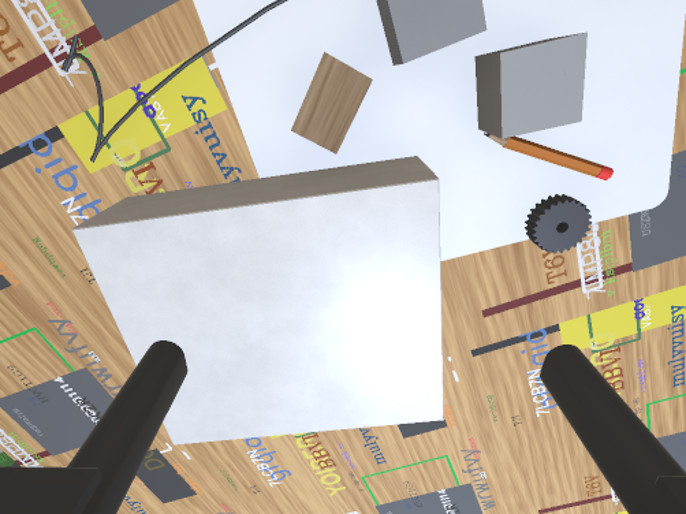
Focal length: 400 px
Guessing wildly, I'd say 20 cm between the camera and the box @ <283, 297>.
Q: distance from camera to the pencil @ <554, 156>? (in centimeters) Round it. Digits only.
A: 32
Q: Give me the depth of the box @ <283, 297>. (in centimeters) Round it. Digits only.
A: 29
